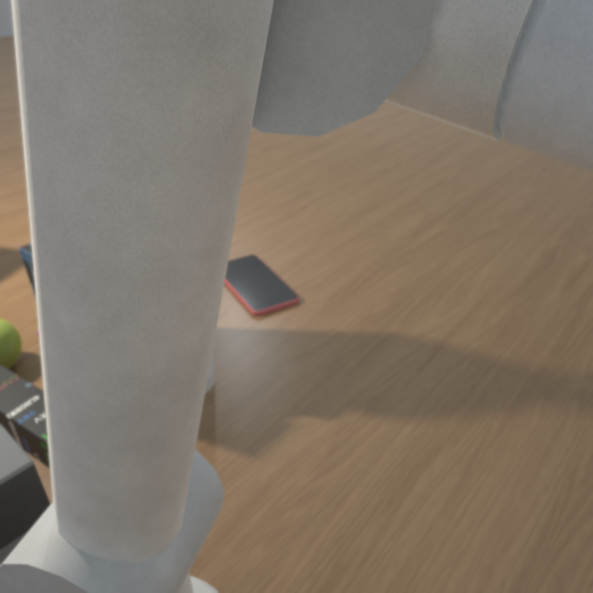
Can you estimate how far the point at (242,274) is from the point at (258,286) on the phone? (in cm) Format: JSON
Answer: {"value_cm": 4.2}
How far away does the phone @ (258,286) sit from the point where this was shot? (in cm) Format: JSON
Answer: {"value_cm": 77.5}
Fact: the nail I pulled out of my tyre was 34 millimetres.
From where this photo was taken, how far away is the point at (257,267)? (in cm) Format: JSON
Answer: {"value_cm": 82.1}
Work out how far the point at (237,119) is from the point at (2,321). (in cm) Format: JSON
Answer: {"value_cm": 58.9}
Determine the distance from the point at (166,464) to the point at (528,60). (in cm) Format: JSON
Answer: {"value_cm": 18.1}
